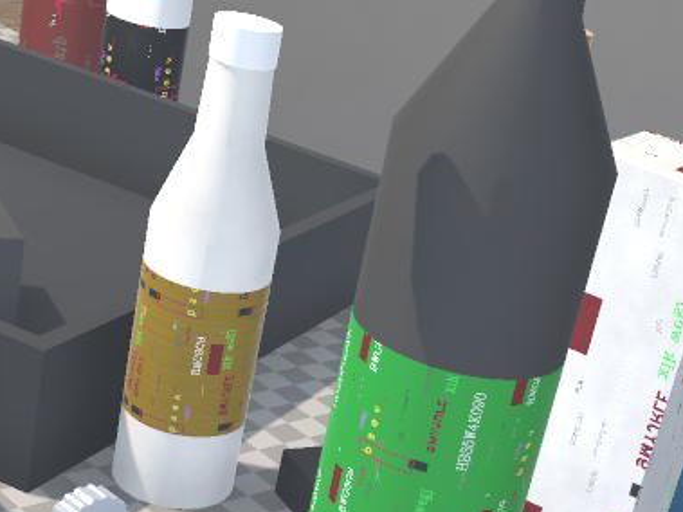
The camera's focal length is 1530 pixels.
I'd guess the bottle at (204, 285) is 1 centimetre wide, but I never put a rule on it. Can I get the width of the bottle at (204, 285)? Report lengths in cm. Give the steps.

Distance from the camera: about 70.1 cm
Edges: (145, 251), (272, 270)
Apparent span = sqrt((272 - 145)^2 + (270 - 251)^2) = 128 px
Real span = distance from the camera * apparent span / focal length = 70.1 * 128 / 1530 = 5.9 cm
